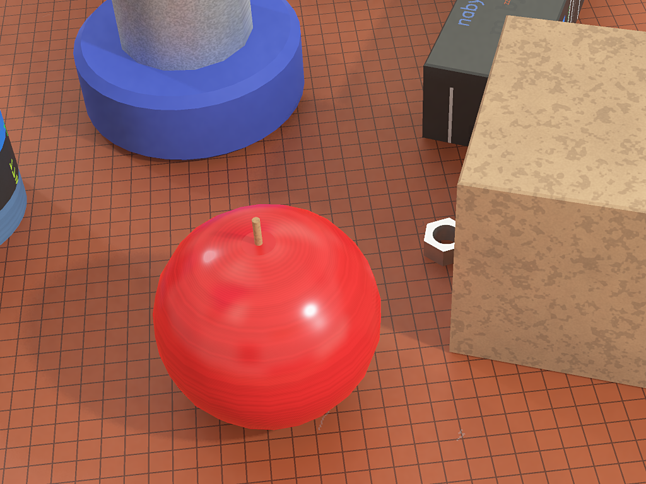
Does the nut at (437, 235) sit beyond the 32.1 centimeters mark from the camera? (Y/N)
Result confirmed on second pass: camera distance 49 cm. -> Y
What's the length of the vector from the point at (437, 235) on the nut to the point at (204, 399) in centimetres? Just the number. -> 13.9
